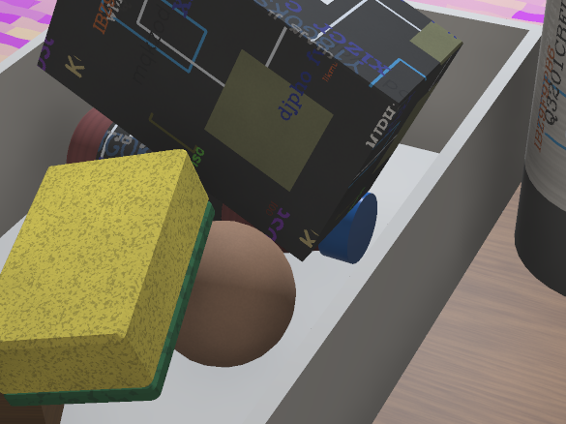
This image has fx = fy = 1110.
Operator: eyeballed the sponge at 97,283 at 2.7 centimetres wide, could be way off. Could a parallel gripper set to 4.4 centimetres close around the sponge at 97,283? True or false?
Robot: False.
